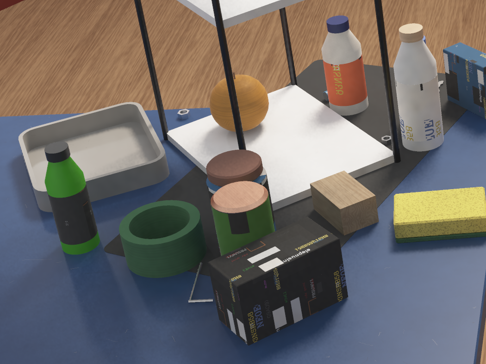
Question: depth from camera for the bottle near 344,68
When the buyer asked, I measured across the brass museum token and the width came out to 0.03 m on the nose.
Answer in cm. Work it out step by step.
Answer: Actual size ≈ 5.3 cm
Endpoints: (324, 68), (362, 62)
Size in pixels = √((362 - 324)² + (68 - 62)²) = 38 px
Focal length ≈ 1390 px
Distance from the camera = focal length · actual size / size in pixels = 1390 · 5.3 / 38 = 193.9 cm
